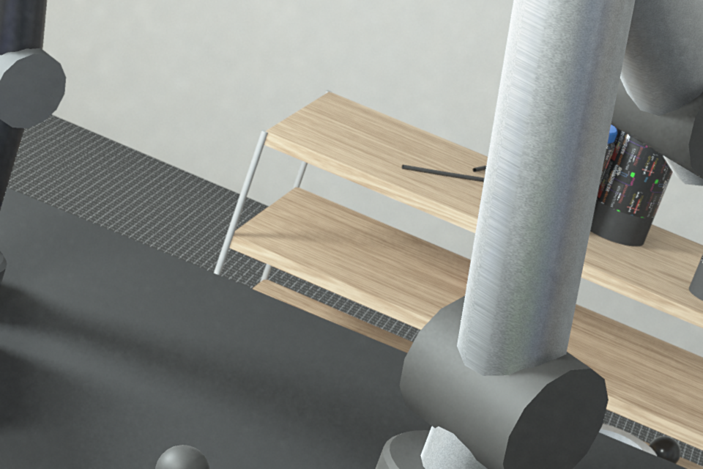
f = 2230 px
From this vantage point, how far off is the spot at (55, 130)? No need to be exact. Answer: 4.7 metres, roughly.
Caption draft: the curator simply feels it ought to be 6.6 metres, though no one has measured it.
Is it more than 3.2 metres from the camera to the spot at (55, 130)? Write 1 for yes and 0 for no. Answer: 1
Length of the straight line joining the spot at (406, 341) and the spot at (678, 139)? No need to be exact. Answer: Somewhere around 1.3 metres.
